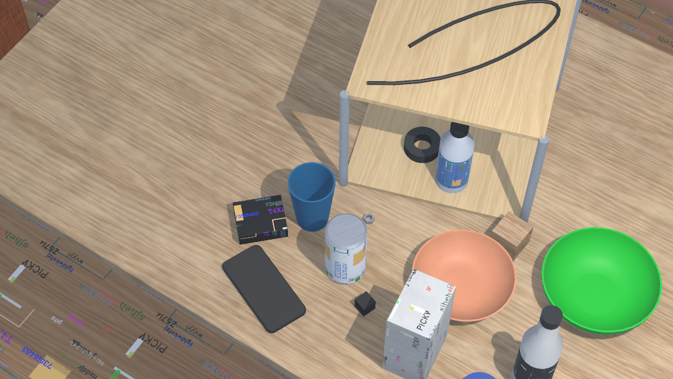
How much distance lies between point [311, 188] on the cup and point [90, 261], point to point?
1.04 metres
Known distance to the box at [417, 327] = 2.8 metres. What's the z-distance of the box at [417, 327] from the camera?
2.8 metres
